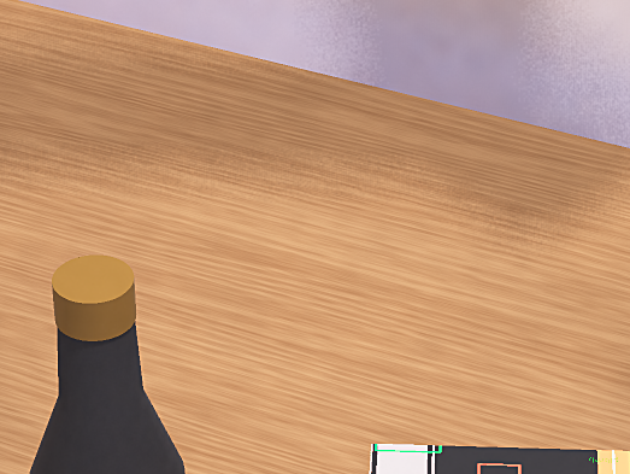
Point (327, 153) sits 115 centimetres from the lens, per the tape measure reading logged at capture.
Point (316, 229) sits 110 centimetres from the camera.
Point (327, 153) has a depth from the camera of 115 centimetres.
